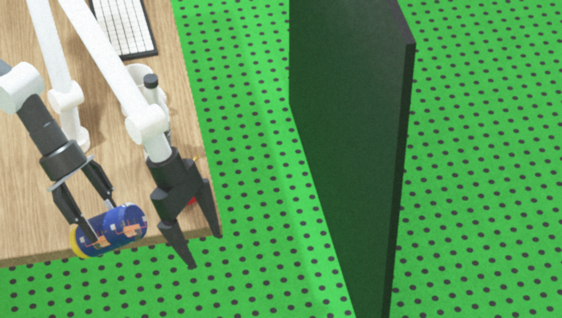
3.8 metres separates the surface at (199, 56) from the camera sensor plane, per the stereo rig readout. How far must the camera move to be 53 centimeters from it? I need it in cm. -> 327
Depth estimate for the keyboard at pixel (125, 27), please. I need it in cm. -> 287
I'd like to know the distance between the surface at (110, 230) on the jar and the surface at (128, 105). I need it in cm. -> 27
